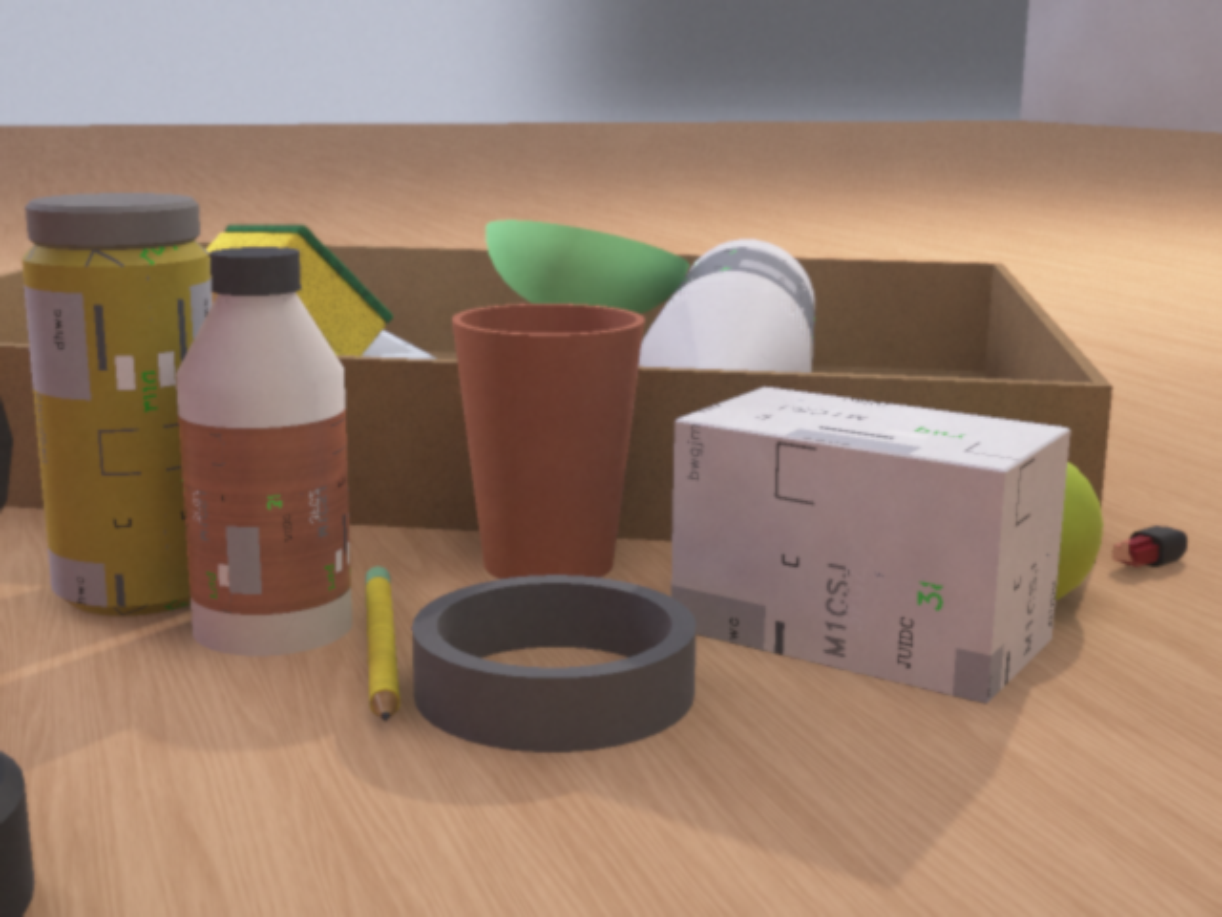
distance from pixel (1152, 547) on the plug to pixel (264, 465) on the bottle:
0.356 meters
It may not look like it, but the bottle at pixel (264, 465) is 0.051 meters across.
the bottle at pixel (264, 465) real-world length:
0.131 meters
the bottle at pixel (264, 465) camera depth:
0.471 meters
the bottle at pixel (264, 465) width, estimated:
0.051 meters
